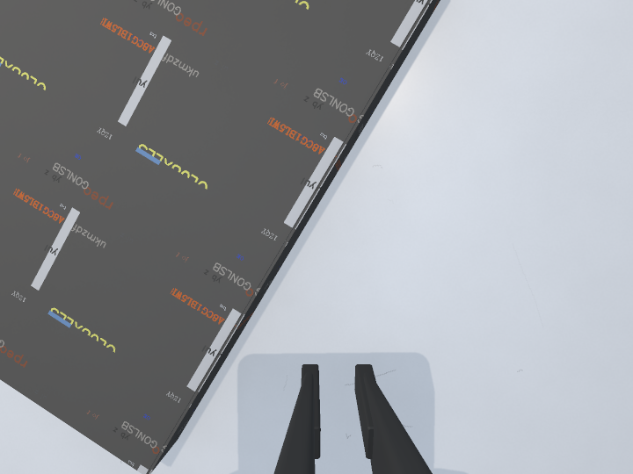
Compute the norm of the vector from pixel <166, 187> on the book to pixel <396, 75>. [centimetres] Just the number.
9.5
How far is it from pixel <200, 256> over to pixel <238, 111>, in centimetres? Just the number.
5.2
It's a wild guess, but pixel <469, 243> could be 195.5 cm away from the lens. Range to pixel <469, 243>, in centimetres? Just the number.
15.7
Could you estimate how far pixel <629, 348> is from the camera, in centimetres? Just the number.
15.4
